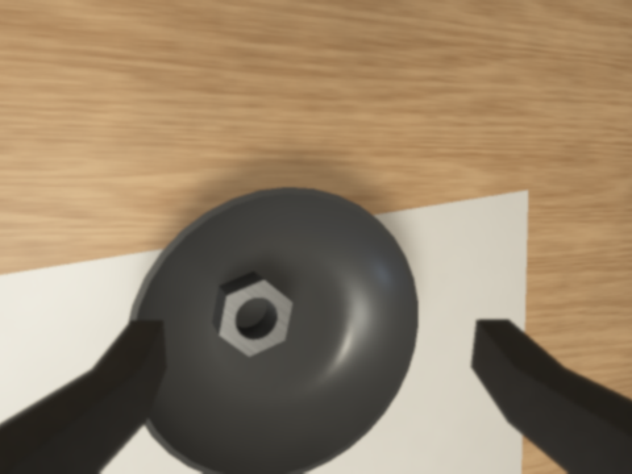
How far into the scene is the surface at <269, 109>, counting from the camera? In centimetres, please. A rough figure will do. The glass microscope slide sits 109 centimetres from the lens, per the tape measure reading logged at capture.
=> 24 centimetres
